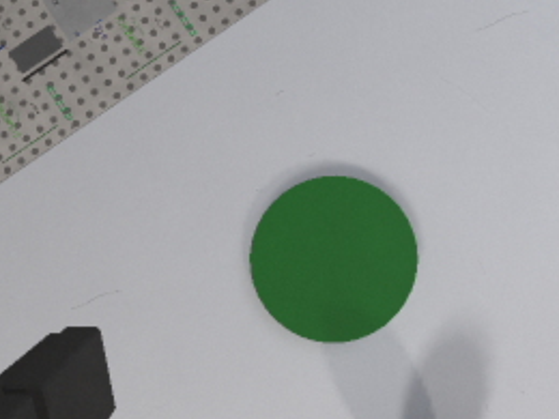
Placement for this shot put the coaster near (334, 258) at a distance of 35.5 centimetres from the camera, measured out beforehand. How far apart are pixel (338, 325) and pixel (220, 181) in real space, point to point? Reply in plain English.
It comes to 12.1 centimetres.

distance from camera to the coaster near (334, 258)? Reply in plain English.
35.5 centimetres.

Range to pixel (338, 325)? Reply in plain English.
That's 34.6 centimetres.

